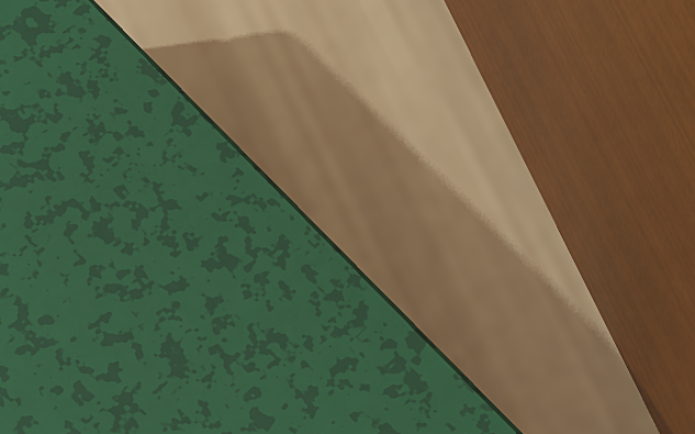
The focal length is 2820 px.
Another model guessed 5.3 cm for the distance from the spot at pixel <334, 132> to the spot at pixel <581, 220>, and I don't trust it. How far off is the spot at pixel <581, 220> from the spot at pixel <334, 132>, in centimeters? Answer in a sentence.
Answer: Between the spot at pixel <334, 132> and the spot at pixel <581, 220>, the distance is 3.9 cm.
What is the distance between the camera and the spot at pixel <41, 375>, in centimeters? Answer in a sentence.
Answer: The camera is separated from the spot at pixel <41, 375> by 34.4 cm.
